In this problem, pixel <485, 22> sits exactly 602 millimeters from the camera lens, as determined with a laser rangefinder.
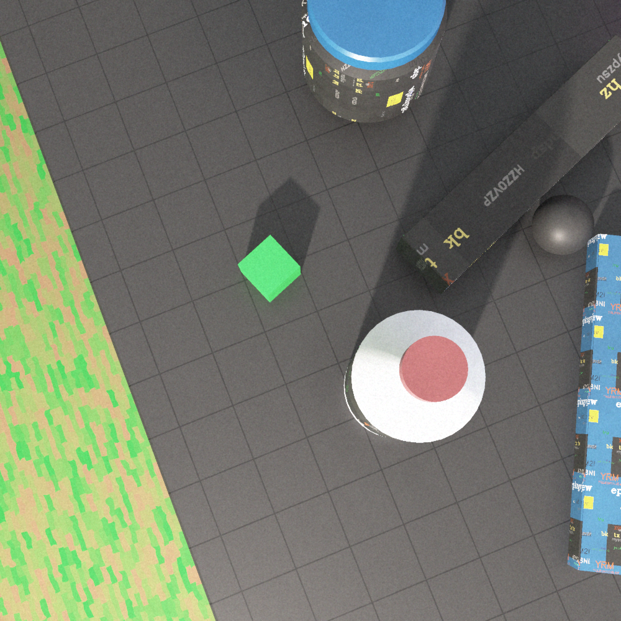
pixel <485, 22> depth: 602 millimeters
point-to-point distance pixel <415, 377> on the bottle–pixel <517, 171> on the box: 222 millimeters
